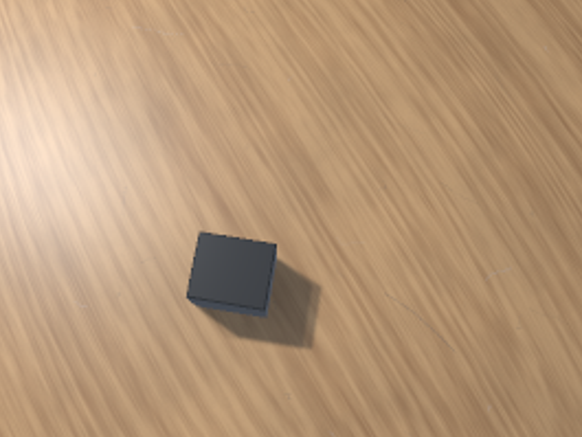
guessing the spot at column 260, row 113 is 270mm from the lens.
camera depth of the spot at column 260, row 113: 299mm.
